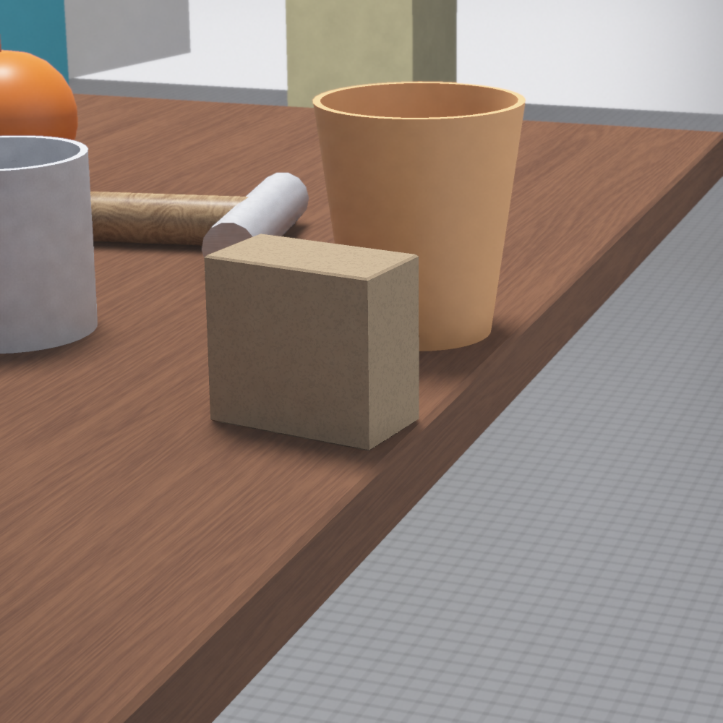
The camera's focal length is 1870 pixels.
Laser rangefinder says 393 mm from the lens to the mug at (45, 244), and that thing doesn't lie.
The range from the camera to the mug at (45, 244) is 393 mm.
